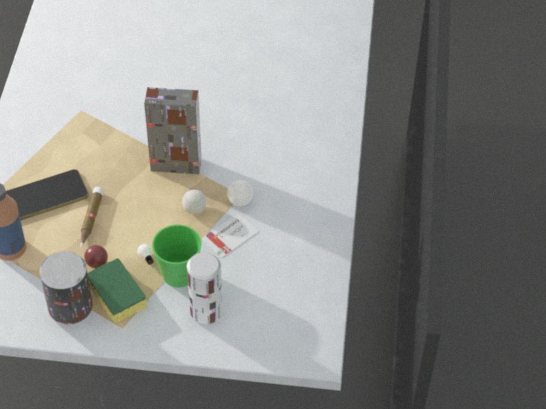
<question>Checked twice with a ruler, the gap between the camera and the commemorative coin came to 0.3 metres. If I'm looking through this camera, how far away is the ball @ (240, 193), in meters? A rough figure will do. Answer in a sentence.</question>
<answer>The z-distance from the camera to the ball @ (240, 193) is 2.2 metres.</answer>
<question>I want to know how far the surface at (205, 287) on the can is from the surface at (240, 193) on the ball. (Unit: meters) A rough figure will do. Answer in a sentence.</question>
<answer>Measured point to point, the surface at (205, 287) on the can and the surface at (240, 193) on the ball are 0.3 metres apart.</answer>
